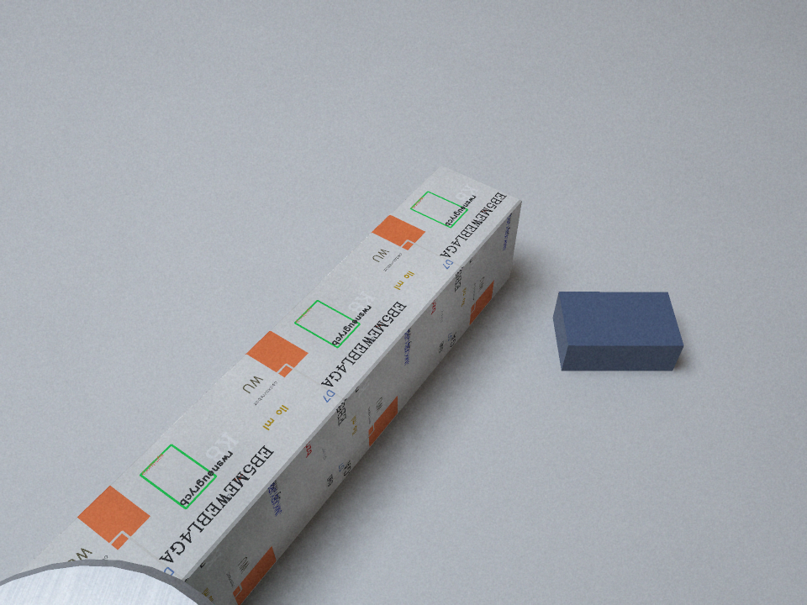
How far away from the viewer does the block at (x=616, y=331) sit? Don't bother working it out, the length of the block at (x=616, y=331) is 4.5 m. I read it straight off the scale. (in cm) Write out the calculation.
4.5 m can't be right, so I'll go by the picture.
Physical size ≈ 4.5 cm
Opposite edges: (555, 331), (679, 331)
Size in the image = 679 - 555 = 124 px
Focal length ≈ 780 px
Distance = focal length * physical size / size in the image = 780 * 4.5 / 124 = 28.3 cm
